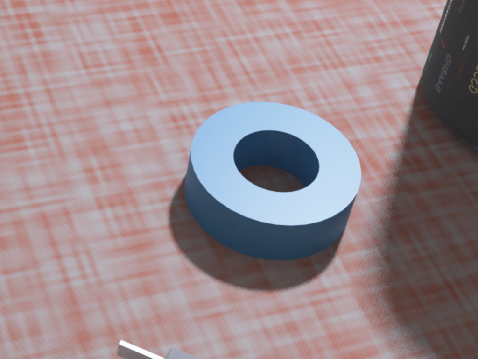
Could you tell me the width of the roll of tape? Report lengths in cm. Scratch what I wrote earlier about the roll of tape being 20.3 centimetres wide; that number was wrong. around 6.1 centimetres
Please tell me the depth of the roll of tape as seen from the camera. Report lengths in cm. around 39.5 centimetres
